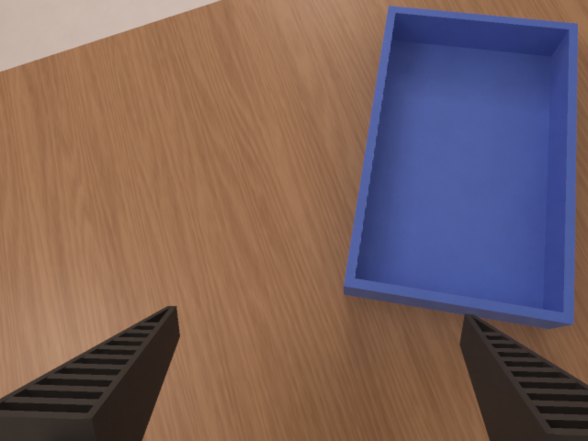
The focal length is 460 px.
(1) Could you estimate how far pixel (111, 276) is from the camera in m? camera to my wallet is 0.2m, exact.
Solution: 0.242
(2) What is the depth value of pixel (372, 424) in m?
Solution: 0.207
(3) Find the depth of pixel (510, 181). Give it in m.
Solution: 0.231
